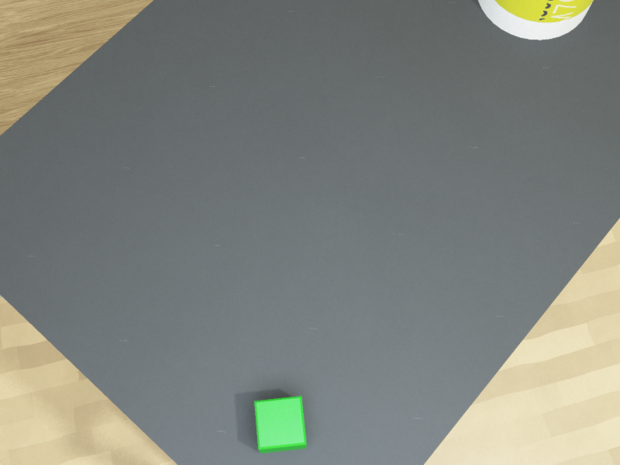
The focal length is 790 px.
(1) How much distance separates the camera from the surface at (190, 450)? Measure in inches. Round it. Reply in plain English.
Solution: Approximately 14 inches.
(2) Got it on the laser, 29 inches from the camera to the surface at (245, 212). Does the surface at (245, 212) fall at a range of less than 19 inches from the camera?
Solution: no
